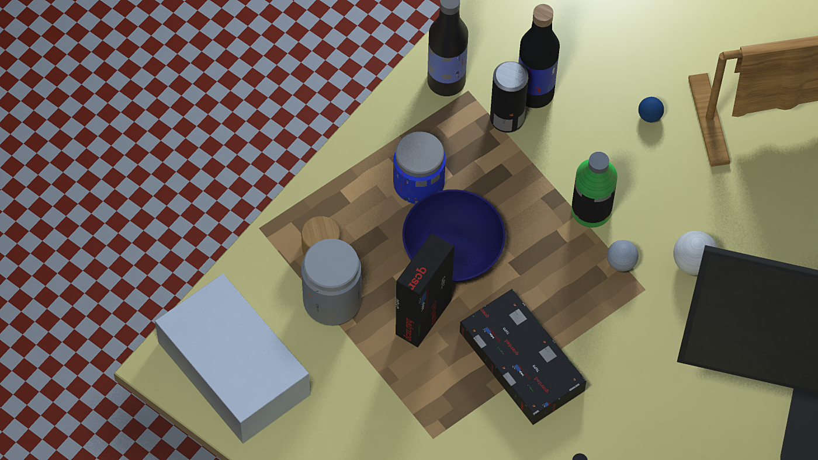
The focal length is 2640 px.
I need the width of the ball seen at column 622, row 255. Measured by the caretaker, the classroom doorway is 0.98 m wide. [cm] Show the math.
Distance from the camera ≈ 392.9 cm
Edges: (606, 255), (638, 255)
Size in the image = 638 − 606 = 32 px
Physical size = distance from the camera × size in the image ÷ focal length = 392.9 × 32 ÷ 2640 = 4.8 cm
